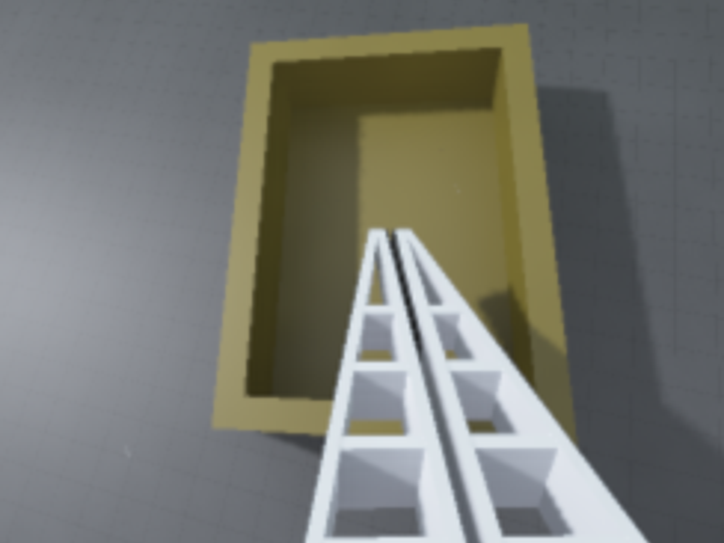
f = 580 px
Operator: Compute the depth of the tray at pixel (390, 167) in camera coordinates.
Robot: 16.9 cm
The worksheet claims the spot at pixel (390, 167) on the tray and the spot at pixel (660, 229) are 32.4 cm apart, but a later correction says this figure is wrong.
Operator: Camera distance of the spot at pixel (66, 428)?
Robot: 16.2 cm
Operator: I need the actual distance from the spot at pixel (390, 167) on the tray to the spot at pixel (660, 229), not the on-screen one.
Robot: 7.2 cm
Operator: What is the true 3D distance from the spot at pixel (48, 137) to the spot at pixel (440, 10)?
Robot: 14 cm
